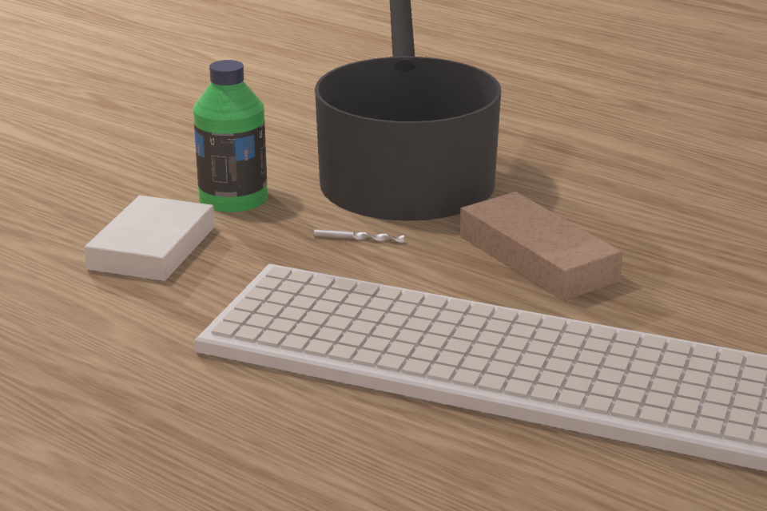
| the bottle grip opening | 0.062m |
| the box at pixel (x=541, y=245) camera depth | 1.169m |
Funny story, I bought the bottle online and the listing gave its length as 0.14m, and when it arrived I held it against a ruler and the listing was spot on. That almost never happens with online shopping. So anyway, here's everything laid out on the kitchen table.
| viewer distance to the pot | 1.275m |
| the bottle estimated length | 0.14m |
